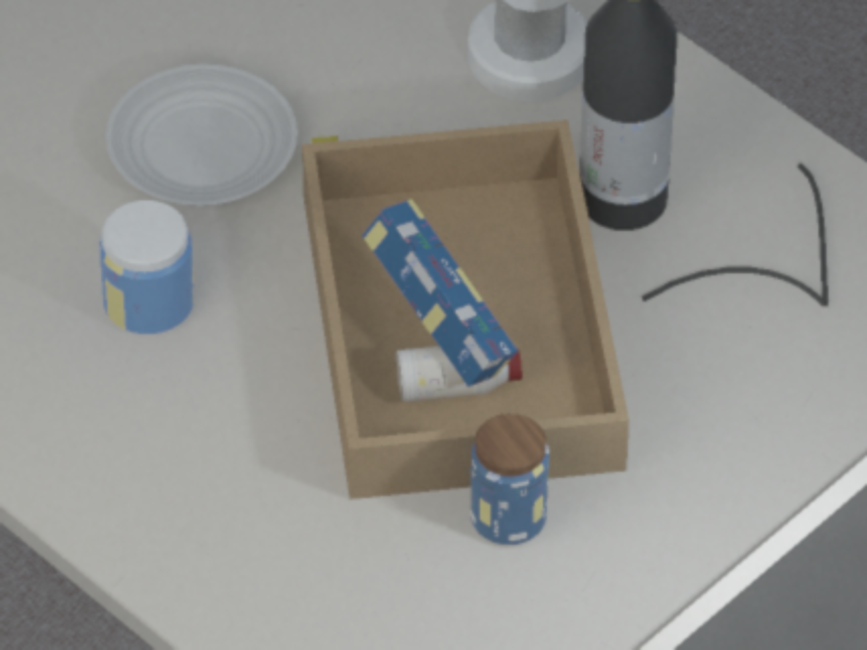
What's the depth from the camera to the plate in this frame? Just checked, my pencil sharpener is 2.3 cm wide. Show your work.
Real size ≈ 18.6 cm
Edge pixels: (106, 134), (296, 134)
Apparent size = 296 − 106 = 190 px
Focal length ≈ 4890 px
Depth = focal length × real size ÷ apparent size = 4890 × 18.6 ÷ 190 = 478.7 cm
